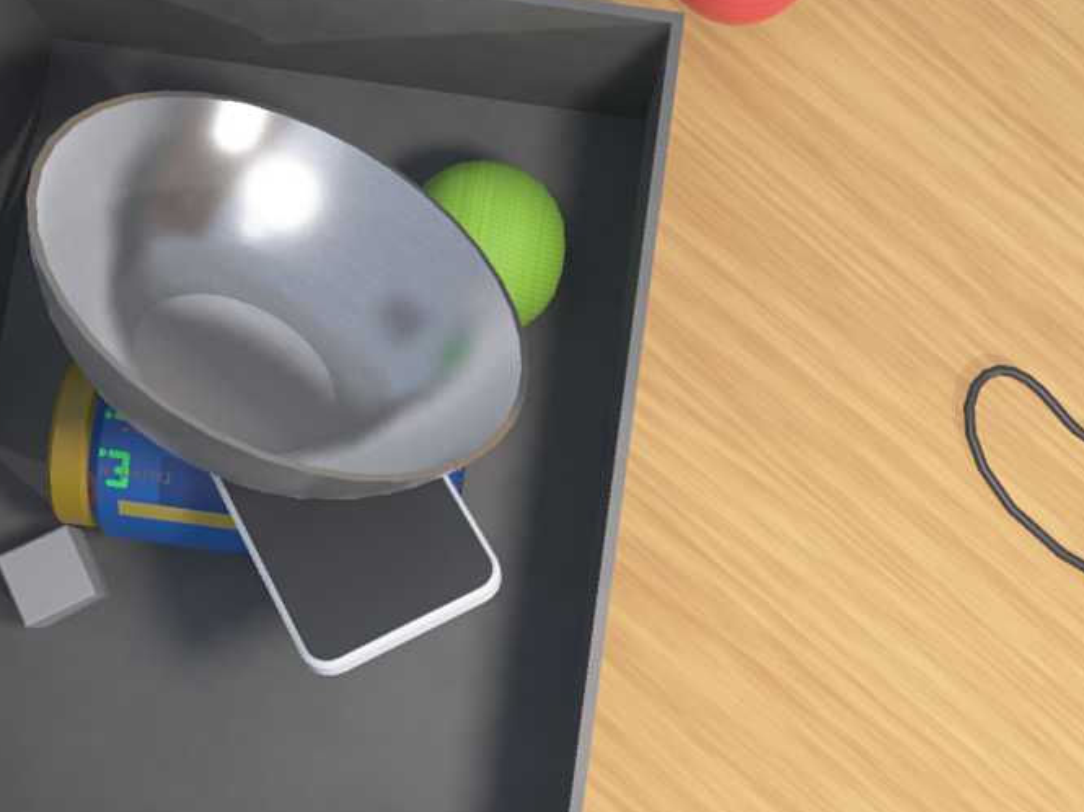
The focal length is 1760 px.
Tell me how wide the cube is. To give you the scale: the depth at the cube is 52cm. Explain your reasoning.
Distance from the camera ≈ 52.0 cm (from the question)
Edges: (12, 594), (93, 559)
Size in the image = √((93 − 12)² + (594 − 559)²) = 88 px
Physical size = distance from the camera × size in the image ÷ focal length = 52.0 × 88 ÷ 1760 = 2.6 cm
